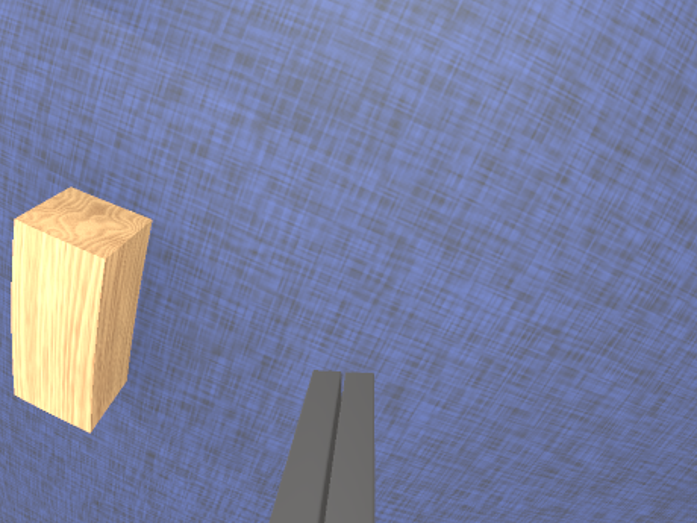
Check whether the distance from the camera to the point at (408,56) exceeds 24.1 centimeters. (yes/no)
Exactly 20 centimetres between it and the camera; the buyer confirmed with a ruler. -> no
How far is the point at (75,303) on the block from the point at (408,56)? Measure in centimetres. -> 17
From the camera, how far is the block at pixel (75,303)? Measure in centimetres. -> 20.9
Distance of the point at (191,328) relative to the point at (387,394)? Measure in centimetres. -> 10.3
